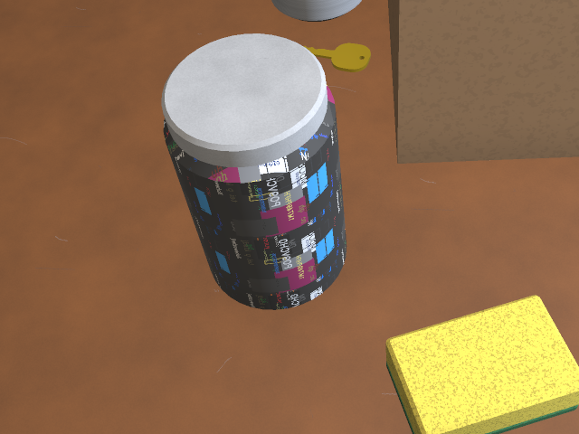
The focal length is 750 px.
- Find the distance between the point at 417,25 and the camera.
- Approximately 41.1 centimetres.
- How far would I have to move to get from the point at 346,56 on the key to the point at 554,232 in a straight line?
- Approximately 20.7 centimetres.
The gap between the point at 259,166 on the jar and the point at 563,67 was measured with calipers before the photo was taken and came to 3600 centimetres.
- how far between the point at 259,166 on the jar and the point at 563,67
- Roughly 20 centimetres. The 3600 centimetres figure must have the wrong number or unit.
